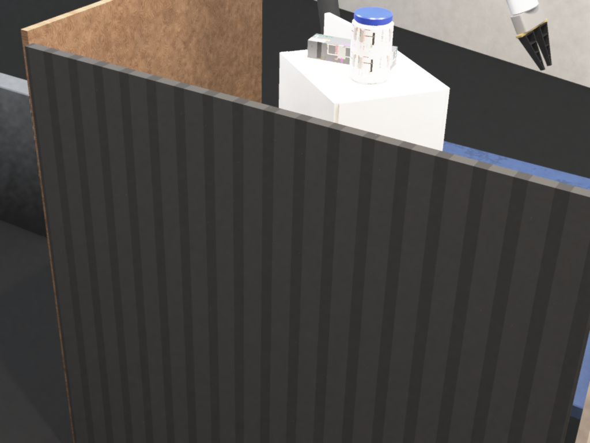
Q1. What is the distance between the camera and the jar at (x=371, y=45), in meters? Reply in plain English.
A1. It's about 1.77 m away.

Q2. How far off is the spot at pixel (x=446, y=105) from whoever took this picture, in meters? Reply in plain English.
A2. Depth: 1.83 m.

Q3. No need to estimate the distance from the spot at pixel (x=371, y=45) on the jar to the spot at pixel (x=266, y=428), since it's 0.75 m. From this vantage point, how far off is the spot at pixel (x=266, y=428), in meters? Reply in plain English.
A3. That's 1.71 m.

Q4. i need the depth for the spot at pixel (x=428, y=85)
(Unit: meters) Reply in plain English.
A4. 1.82 m from the camera.

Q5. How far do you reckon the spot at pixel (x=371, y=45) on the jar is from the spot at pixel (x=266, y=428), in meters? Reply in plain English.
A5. 0.75 m

